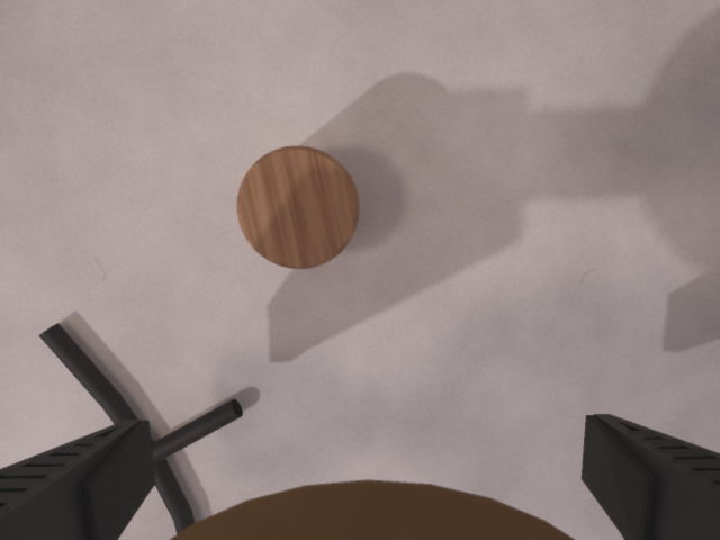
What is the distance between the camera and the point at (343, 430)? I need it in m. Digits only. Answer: 0.155
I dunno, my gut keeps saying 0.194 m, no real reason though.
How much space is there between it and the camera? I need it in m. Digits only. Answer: 0.155
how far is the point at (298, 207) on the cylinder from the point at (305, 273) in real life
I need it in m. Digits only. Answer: 0.034
